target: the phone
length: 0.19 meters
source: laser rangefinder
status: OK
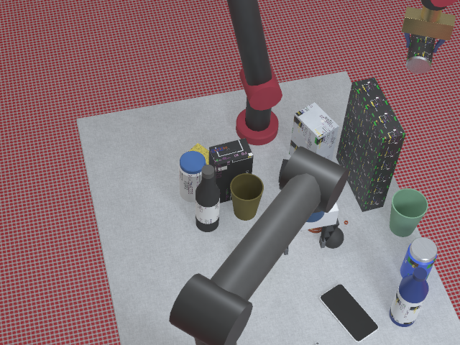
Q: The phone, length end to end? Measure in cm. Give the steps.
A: Real size = 19.0 cm (from the question)
There's nothing to calculate: the length is 19.0 cm.
